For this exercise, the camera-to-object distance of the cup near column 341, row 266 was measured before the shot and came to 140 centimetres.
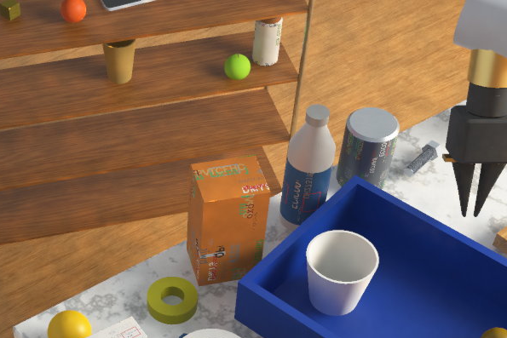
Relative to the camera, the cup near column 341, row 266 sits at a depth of 140 centimetres.
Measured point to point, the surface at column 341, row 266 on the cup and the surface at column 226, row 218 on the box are 20 centimetres apart.
